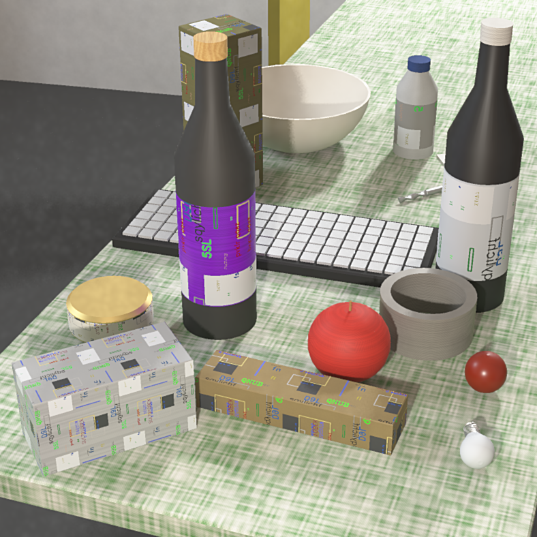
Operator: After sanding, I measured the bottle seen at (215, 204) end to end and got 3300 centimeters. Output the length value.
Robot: 3300 centimeters can't be right. It looks like about 31 centimeters.
